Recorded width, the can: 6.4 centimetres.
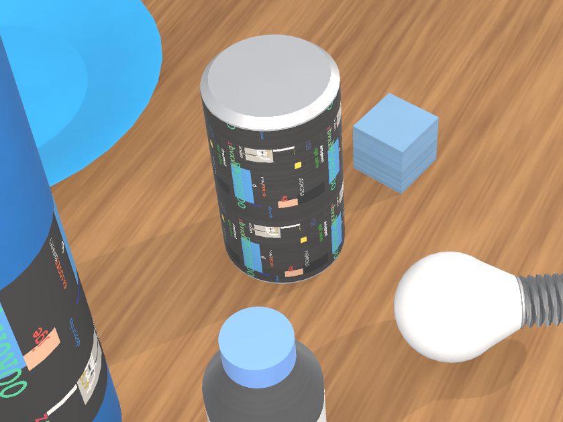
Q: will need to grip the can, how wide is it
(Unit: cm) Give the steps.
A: Real size ≈ 6.4 cm, as given
So the width is 6.4 cm.
